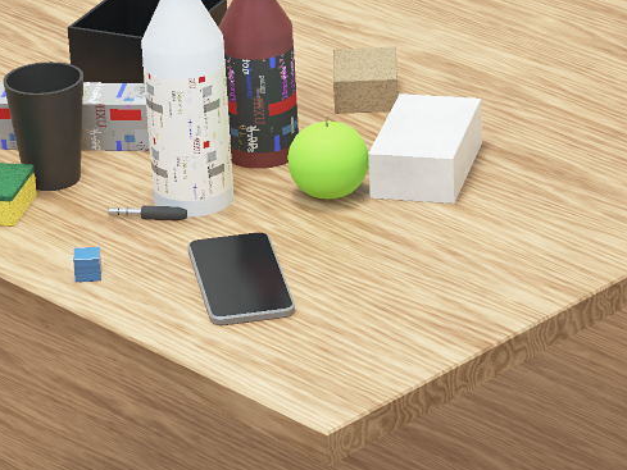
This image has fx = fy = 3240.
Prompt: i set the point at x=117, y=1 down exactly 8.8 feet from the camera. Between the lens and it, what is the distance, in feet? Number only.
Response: 8.8

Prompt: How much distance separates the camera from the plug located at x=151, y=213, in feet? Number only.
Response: 7.9

